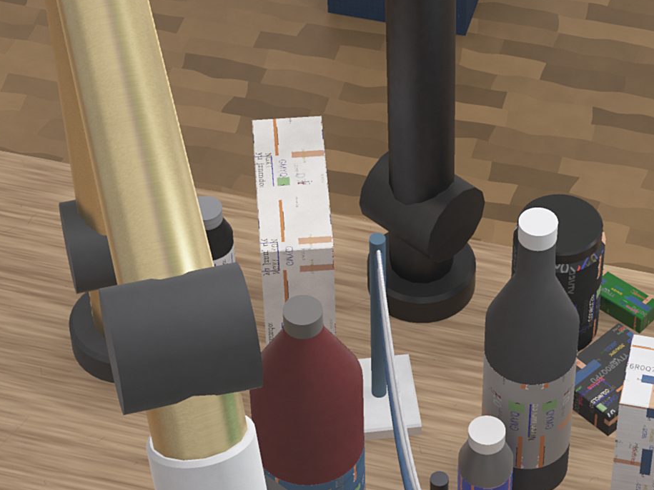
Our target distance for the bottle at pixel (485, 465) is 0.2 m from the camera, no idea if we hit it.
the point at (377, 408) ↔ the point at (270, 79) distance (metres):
1.65
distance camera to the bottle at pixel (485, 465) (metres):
1.93
